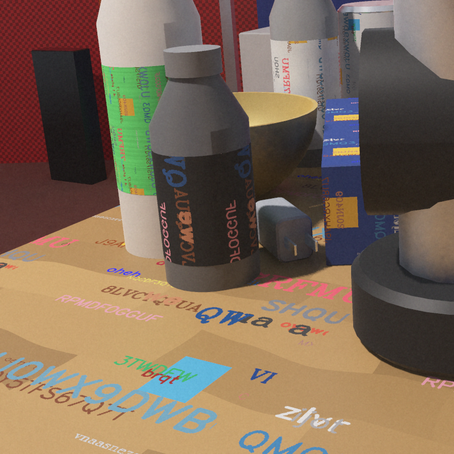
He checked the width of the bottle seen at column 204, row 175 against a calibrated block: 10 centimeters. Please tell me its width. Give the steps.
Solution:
True span ≈ 10.0 cm (as stated)
Answer: 10.0 cm
